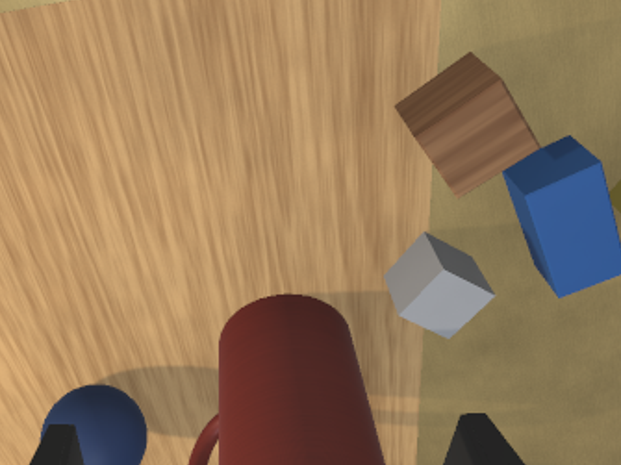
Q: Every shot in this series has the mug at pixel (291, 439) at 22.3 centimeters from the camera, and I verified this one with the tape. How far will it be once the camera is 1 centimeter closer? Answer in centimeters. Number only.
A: 21.3
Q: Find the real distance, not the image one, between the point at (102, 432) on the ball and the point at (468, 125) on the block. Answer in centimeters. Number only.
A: 21.5
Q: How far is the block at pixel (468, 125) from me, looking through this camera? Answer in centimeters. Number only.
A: 22.2
